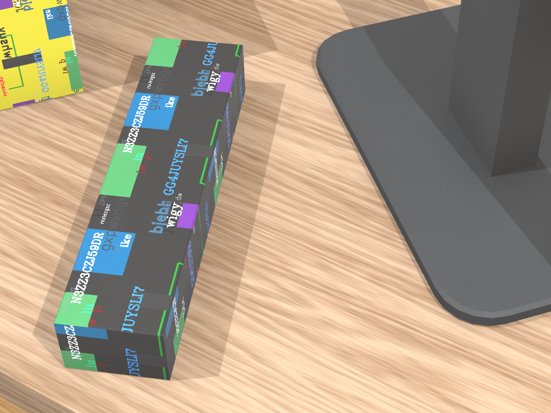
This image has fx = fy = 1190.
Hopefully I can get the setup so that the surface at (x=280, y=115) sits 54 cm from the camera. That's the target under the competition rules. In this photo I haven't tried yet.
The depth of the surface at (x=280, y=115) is 65.8 cm.
